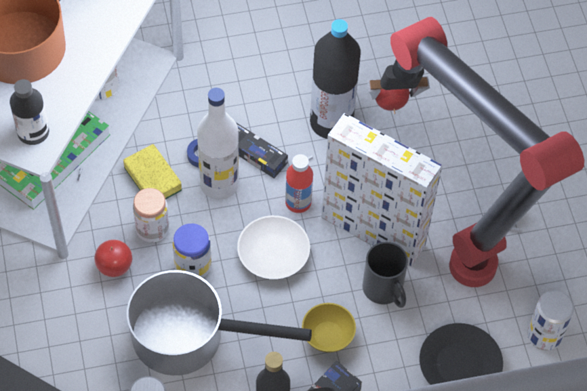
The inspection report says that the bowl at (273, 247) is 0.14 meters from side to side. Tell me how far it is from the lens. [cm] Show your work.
Real span ≈ 14.0 cm, as given
Edge pixels: (237, 247), (309, 247)
Span in pixels = 309 − 237 = 72 px
Focal length ≈ 1480 px
Depth = focal length × real span ÷ span in pixels = 1480 × 14.0 ÷ 72 = 287.8 cm
